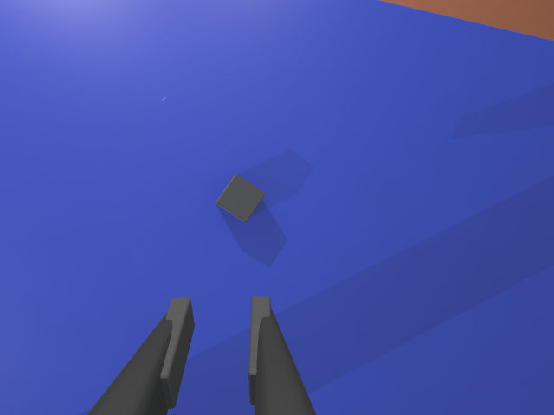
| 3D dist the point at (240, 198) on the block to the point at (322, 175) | 77 millimetres |
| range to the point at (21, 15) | 219 millimetres |
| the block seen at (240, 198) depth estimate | 227 millimetres |
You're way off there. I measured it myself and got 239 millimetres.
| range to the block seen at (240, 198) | 239 millimetres |
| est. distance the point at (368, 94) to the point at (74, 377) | 327 millimetres |
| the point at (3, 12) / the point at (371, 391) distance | 415 millimetres |
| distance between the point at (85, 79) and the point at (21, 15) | 59 millimetres |
